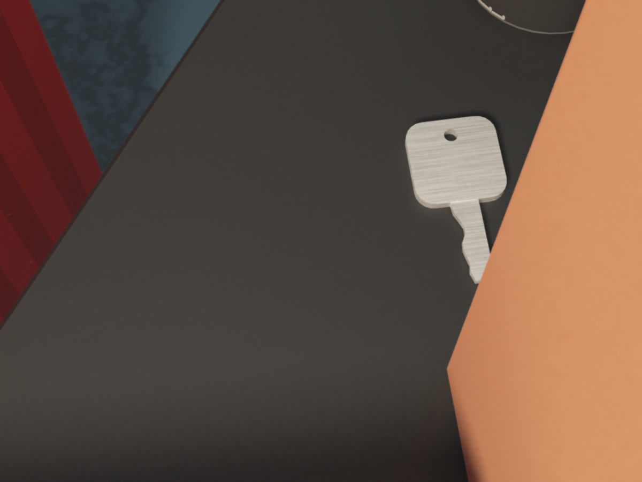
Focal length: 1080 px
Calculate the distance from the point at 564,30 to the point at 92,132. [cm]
97.4 cm.
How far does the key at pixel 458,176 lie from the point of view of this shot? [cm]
30.6 cm.
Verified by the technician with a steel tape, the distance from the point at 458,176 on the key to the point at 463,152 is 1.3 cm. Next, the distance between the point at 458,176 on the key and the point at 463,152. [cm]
1.3 cm.
